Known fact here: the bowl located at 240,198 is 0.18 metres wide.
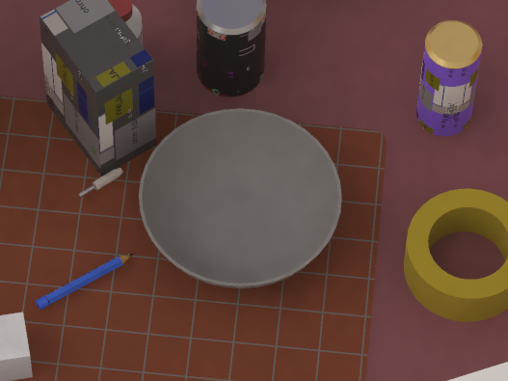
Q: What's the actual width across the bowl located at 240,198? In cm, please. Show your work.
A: True size ≈ 18.0 cm (your figure)
So the width is 18.0 cm.
